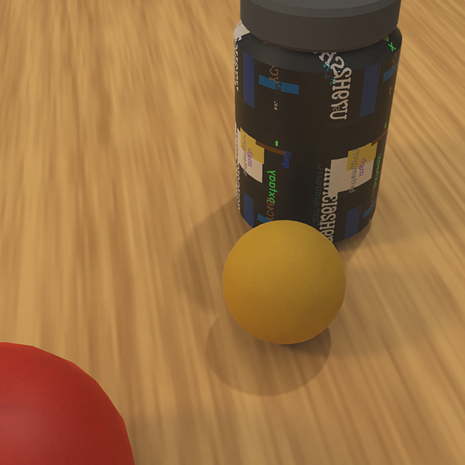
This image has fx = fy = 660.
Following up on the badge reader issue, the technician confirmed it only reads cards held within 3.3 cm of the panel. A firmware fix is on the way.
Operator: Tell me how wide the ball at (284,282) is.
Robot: 4.2 cm
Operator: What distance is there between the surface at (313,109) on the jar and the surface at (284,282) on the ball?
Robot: 6.2 cm
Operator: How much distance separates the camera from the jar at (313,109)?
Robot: 23 cm
